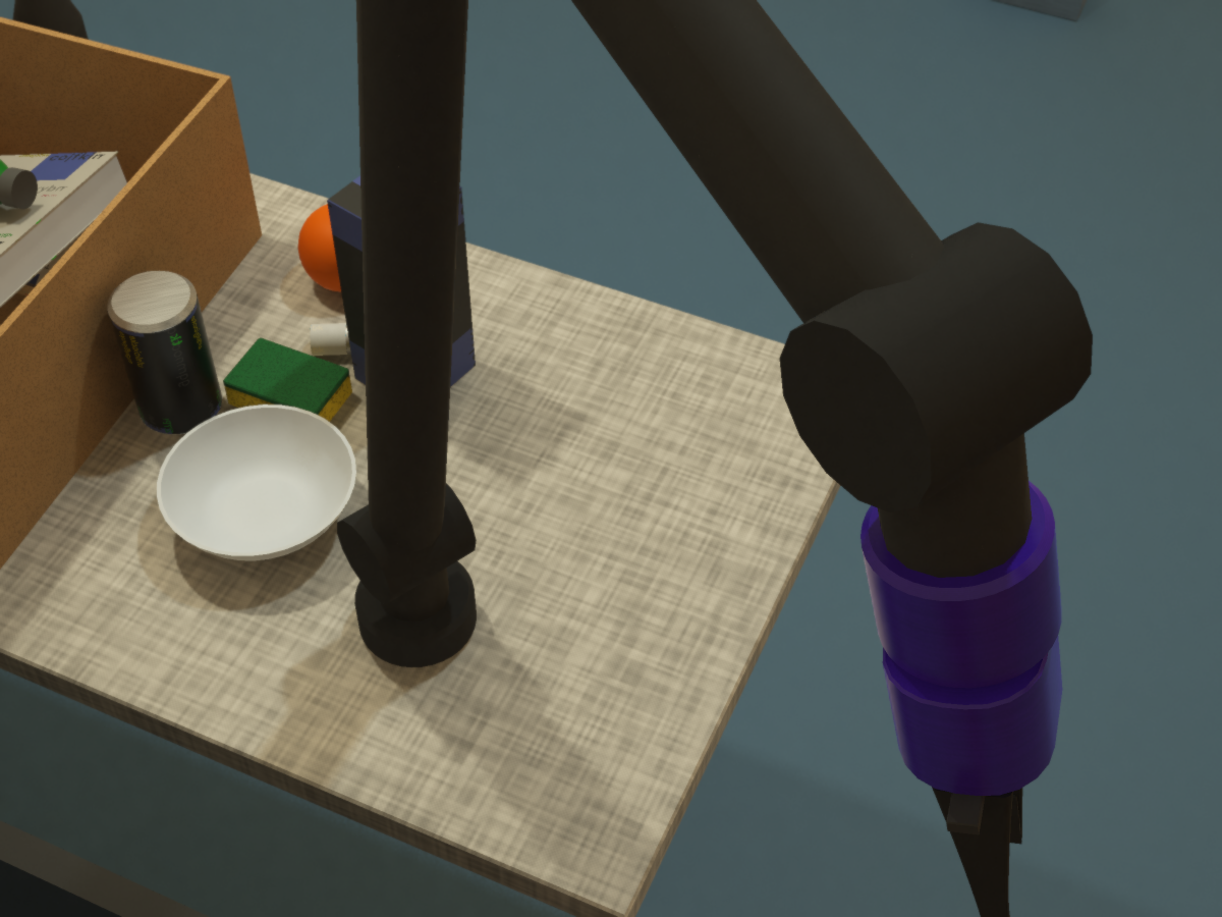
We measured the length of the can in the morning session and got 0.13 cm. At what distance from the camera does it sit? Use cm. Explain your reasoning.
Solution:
0.13 cm can't be right, so I'll go by the picture.
Real size ≈ 12.9 cm
Edges: (143, 273), (190, 429)
Size in pixels = sqrt((190 - 143)^2 + (429 - 273)^2) = 163 px
Focal length ≈ 1680 px
Distance from the camera = focal length * real size / size in pixels = 1680 * 12.9 / 163 = 133.0 cm
